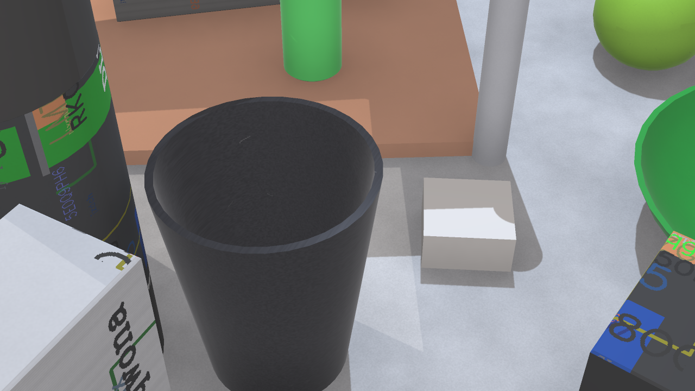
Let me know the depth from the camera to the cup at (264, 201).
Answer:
0.375 metres
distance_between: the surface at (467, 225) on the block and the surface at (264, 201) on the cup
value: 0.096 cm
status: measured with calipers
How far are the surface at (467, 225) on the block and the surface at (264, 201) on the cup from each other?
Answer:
Roughly 0.096 metres. The 0.096 cm figure must have the wrong number or unit.
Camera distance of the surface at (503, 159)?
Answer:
0.475 metres
